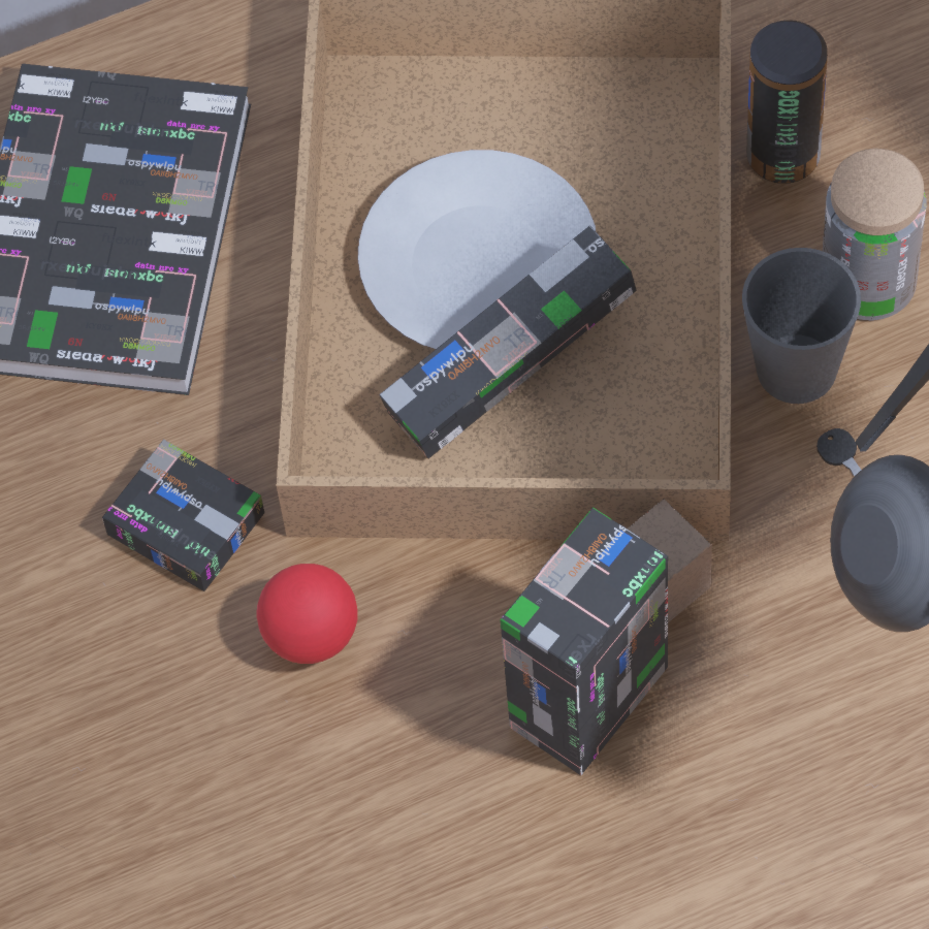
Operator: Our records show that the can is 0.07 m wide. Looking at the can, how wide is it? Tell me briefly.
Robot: 0.07 m
